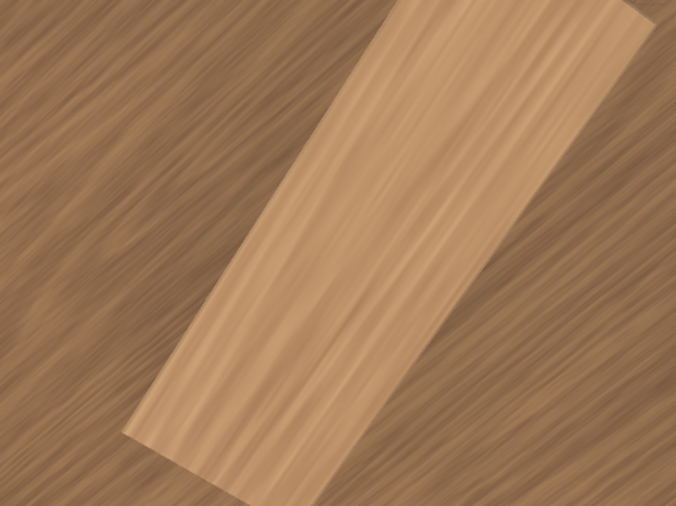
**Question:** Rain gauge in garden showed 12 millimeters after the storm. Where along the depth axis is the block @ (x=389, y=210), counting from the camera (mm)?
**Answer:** 119 millimeters.

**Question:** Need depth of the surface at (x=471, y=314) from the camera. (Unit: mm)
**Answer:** 145 millimeters.

